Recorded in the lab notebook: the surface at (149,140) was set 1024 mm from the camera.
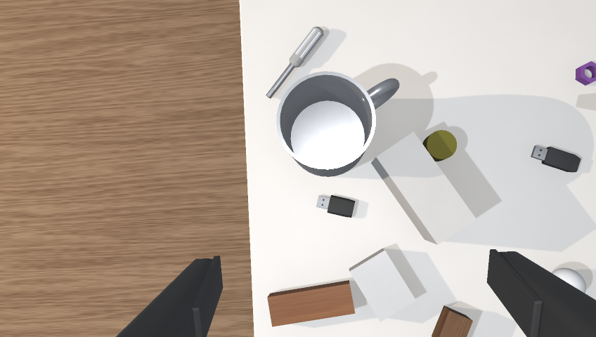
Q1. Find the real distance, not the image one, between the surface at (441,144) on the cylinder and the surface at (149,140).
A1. 830 mm.

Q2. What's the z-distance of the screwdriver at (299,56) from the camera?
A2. 347 mm.

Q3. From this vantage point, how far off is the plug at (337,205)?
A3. 340 mm.

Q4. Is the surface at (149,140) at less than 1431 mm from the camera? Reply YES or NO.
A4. YES.

